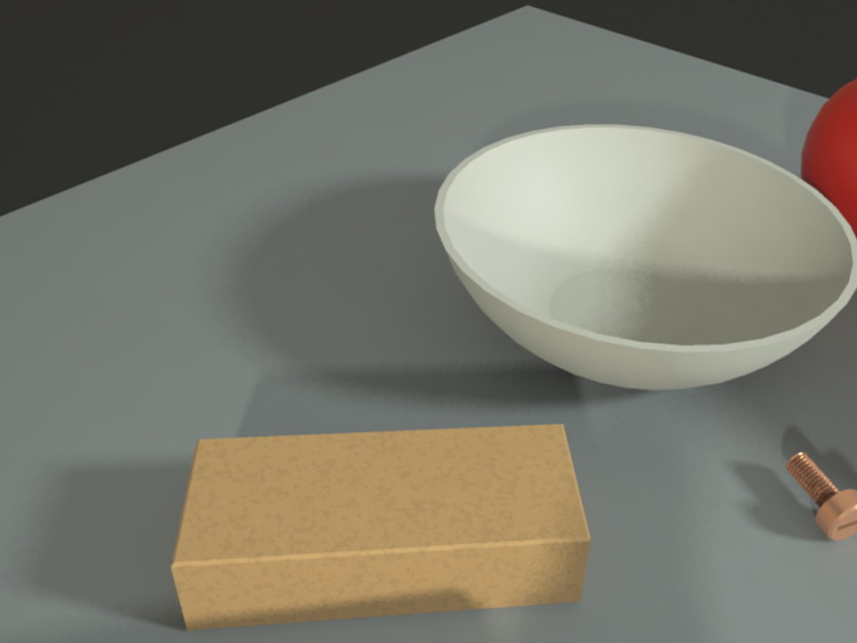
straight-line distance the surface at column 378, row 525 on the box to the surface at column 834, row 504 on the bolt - 131 mm
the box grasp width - 48 mm
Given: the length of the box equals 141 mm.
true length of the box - 141 mm
